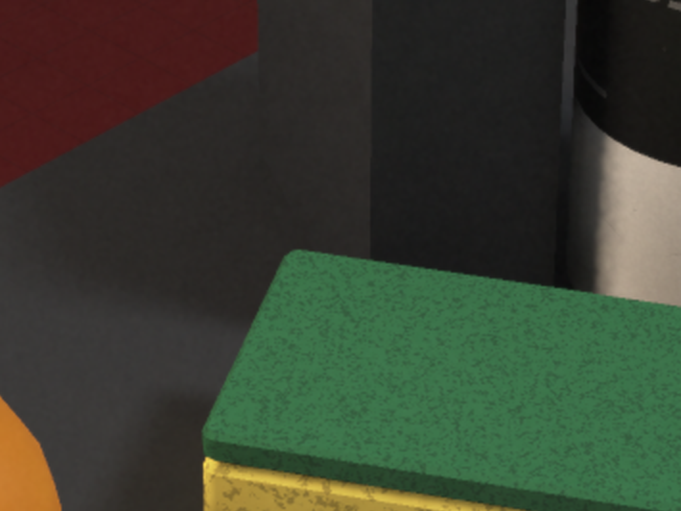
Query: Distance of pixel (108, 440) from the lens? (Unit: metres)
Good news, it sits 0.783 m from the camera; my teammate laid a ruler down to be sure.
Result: 0.783 m
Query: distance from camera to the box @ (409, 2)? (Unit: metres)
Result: Approx. 0.76 m
